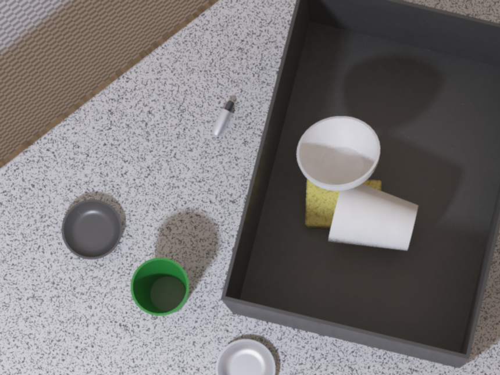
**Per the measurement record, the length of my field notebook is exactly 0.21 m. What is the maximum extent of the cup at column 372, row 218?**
approximately 0.1 m

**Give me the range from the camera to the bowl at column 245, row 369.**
approximately 2.5 m

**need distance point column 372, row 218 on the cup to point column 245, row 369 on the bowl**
approximately 0.27 m

